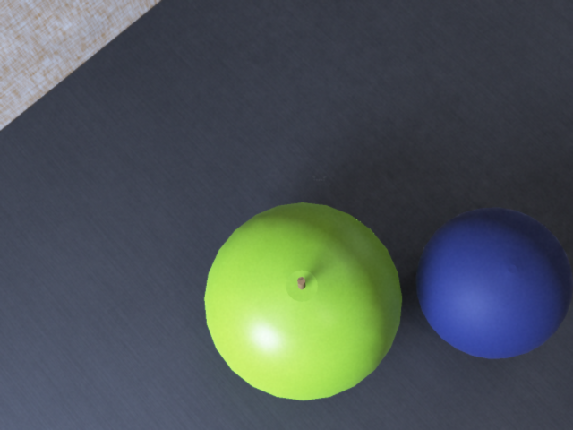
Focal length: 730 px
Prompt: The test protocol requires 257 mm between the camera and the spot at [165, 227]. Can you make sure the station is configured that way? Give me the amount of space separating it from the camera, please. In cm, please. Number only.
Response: 31.4

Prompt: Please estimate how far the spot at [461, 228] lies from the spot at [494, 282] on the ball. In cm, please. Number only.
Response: 2.4

